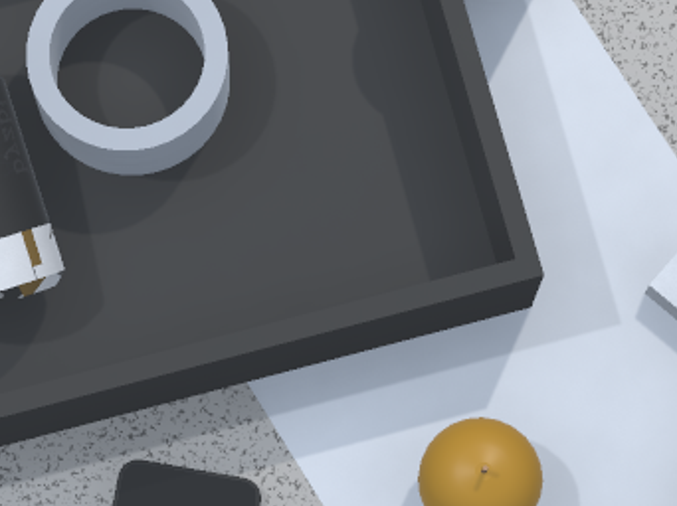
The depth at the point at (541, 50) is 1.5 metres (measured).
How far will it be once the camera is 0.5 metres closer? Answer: That would be 1 metre.
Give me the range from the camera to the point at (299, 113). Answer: That's 1.49 metres.
